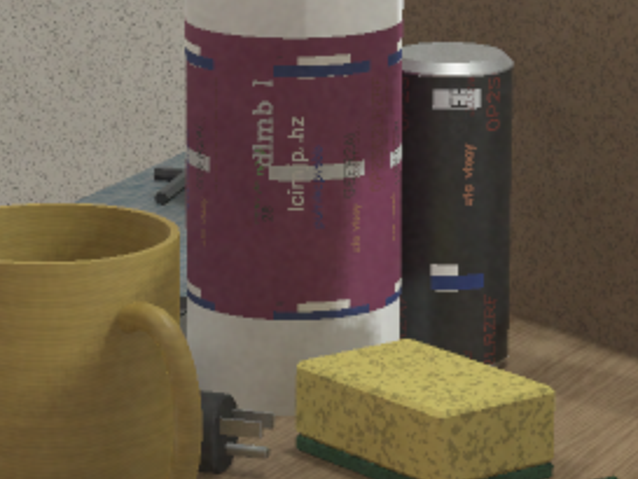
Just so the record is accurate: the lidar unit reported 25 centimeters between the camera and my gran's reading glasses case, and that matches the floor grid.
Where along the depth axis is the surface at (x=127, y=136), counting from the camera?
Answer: 439 centimeters
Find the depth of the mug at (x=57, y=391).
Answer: 125 centimeters
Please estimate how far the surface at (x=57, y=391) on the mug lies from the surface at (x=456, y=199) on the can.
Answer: 29 centimeters
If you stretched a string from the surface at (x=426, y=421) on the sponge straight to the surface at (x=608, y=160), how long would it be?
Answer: 24 centimeters
